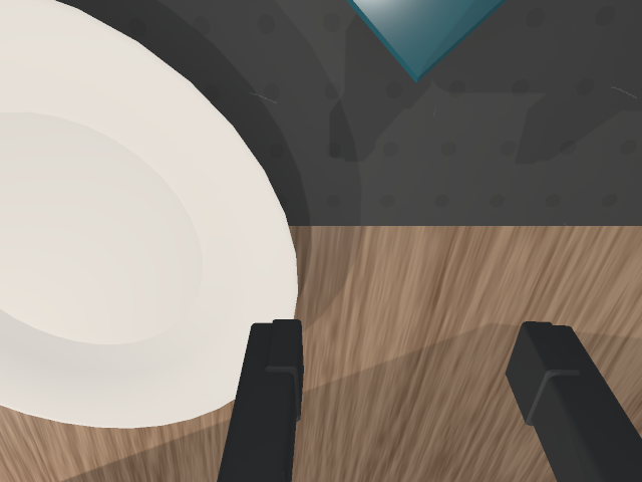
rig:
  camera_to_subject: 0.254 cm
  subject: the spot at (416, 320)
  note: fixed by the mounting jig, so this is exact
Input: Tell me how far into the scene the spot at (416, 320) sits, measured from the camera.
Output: Roughly 0.254 m. The 0.254 cm figure must have the wrong number or unit.
